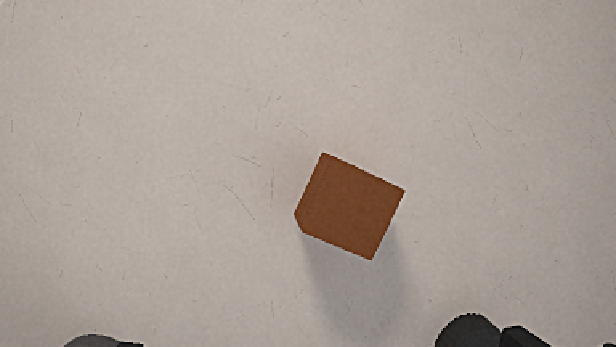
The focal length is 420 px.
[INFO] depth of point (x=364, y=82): 0.22 m
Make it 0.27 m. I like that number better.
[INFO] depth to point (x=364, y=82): 0.22 m
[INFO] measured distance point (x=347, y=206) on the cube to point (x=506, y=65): 0.14 m
